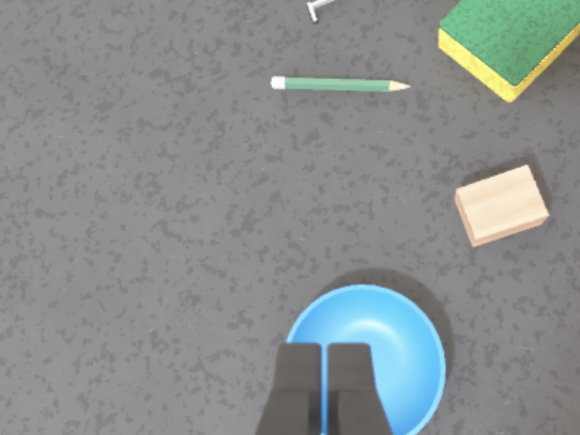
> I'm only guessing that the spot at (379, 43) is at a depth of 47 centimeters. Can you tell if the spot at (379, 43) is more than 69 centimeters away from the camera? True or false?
False.
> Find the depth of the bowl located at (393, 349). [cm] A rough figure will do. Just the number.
41
